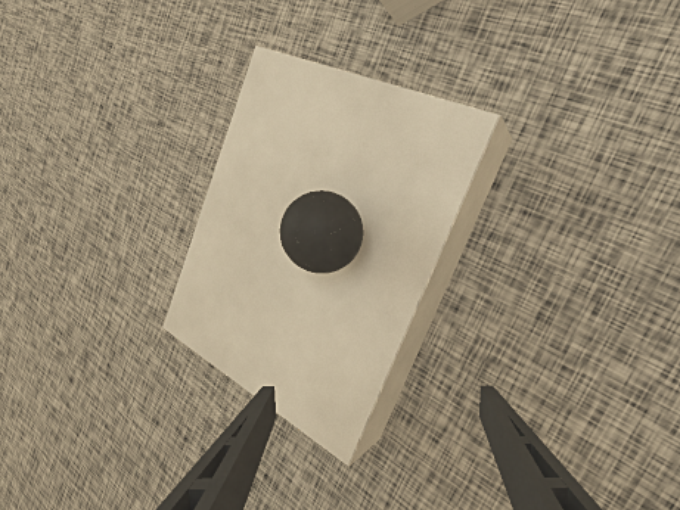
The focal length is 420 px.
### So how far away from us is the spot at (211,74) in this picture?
13.9 inches

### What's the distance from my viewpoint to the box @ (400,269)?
8.7 inches

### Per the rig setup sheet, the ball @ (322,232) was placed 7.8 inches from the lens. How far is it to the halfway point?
3.9 inches

